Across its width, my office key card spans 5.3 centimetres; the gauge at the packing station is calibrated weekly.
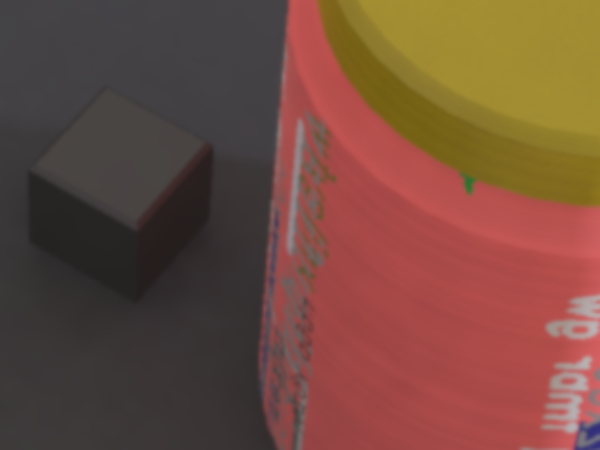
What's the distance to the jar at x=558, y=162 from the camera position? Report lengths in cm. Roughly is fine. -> 42
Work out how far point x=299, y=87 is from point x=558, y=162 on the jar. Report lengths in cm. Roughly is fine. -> 5
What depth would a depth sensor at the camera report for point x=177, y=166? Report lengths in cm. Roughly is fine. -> 53
